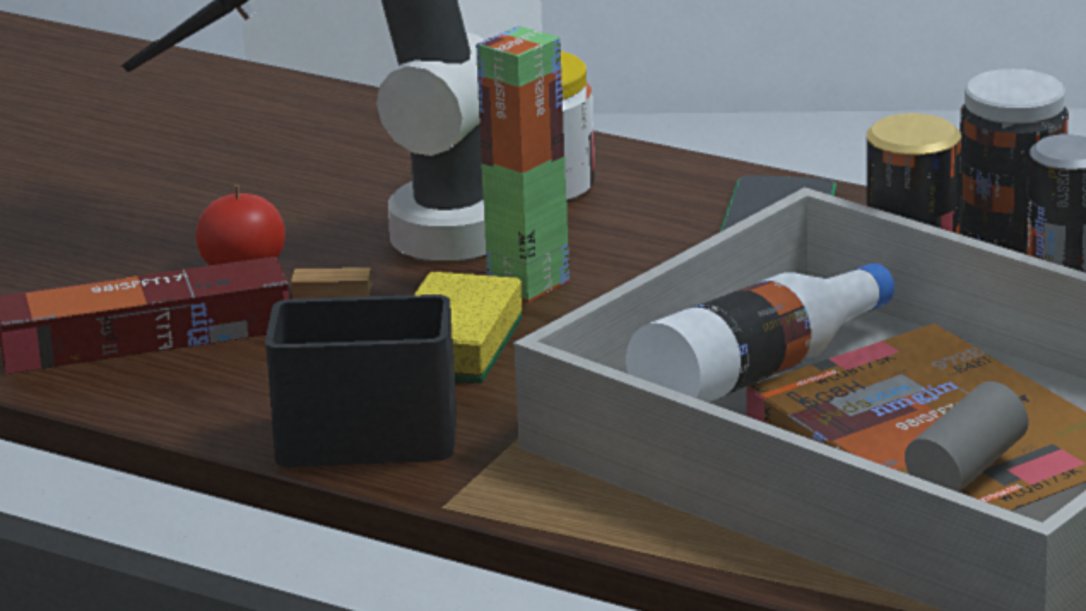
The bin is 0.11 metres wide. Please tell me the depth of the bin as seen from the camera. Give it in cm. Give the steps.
Actual size = 11.0 cm (as stated)
Opposite edges: (269, 384), (453, 376)
Size in the image = sqrt((453 - 269)^2 + (384 - 376)^2) = 184 px
Focal length ≈ 3030 px
Distance = focal length * actual size / size in the image = 3030 * 11.0 / 184 = 181.1 cm
